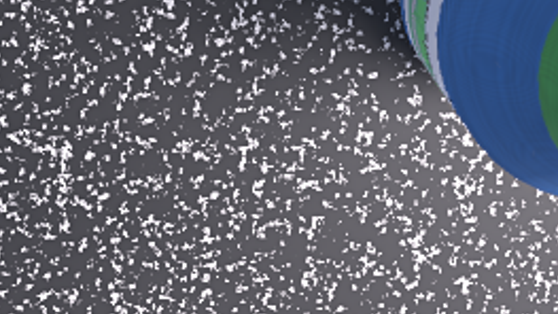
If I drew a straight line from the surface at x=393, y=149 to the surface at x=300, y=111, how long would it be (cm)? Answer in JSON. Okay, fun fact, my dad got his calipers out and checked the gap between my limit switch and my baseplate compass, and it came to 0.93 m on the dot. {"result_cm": 2.3}
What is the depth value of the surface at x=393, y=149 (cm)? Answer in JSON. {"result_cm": 27}
